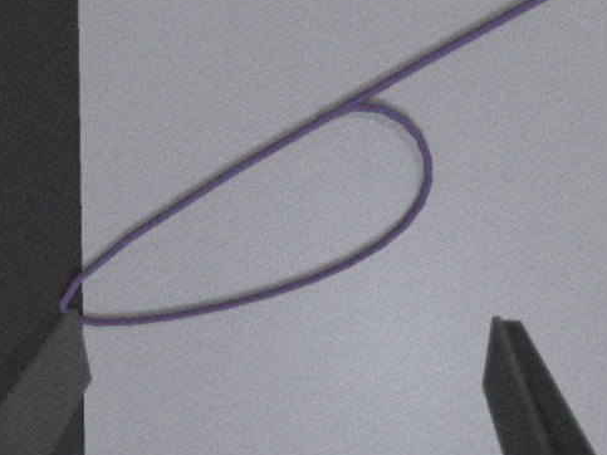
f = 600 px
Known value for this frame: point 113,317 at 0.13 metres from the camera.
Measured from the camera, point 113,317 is 0.13 metres away.
